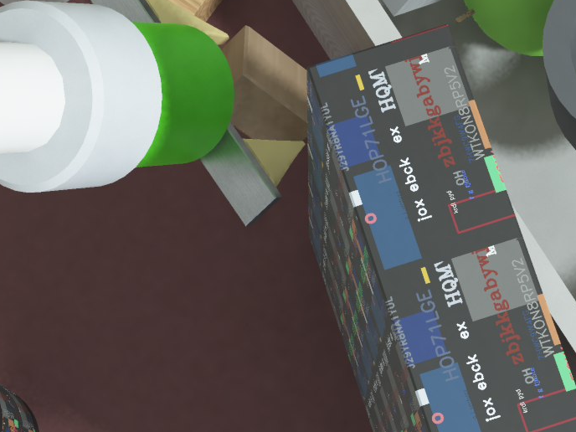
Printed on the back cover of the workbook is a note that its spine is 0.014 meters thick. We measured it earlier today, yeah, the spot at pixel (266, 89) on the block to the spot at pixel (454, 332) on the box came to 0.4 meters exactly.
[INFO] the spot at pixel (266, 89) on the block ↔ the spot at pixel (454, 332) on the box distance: 0.4 meters.
